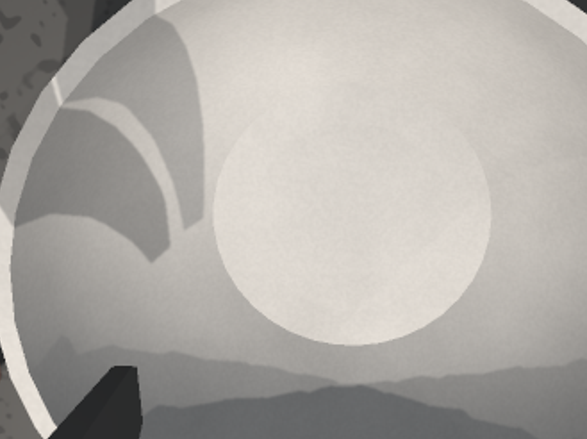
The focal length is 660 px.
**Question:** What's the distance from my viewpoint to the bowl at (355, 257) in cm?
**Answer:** 13.6 cm.

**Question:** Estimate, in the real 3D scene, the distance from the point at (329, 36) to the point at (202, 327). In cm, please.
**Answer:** 6.3 cm.

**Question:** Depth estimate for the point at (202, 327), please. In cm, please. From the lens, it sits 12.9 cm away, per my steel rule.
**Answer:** 12.9 cm.

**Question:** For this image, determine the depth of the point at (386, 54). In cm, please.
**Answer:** 10.9 cm.

